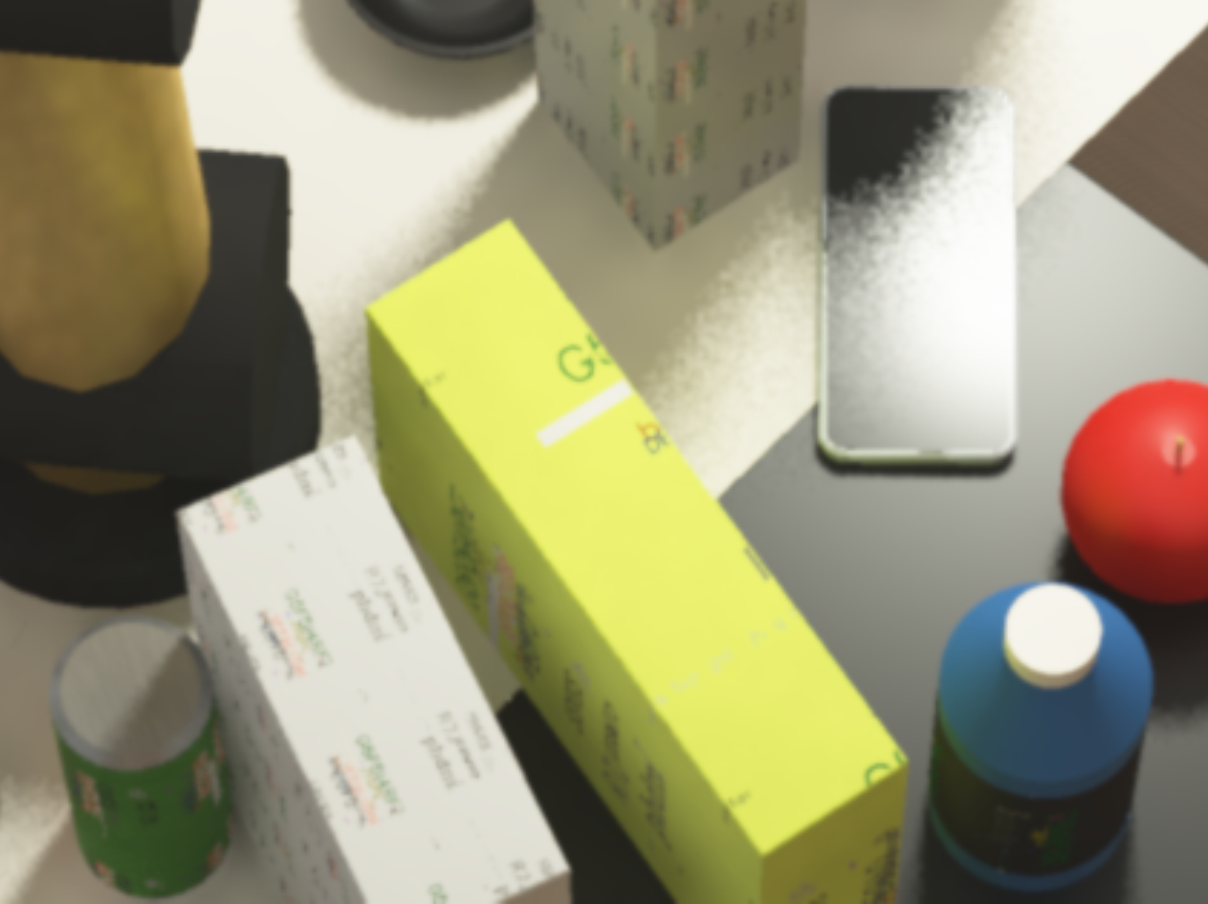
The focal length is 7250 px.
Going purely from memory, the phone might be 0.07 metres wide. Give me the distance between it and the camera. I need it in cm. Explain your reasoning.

Actual size ≈ 6.7 cm
Opposite edges: (822, 275), (1014, 275)
Size in pixels = 1014 − 822 = 192 px
Distance from the camera = focal length × actual size / size in pixels = 7250 × 6.7 / 192 = 253.0 cm
